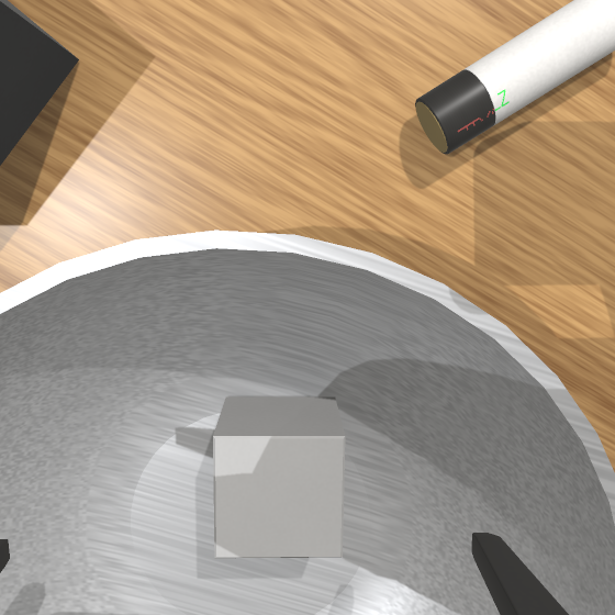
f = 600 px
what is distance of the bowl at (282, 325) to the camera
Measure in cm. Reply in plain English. Around 13.3 centimeters.
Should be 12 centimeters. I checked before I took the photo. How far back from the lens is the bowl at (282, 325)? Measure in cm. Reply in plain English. The depth is 12 centimeters.
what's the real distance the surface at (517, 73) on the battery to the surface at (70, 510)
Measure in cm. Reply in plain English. 13.1 centimeters
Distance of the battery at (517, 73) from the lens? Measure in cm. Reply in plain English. That's 11.5 centimeters.
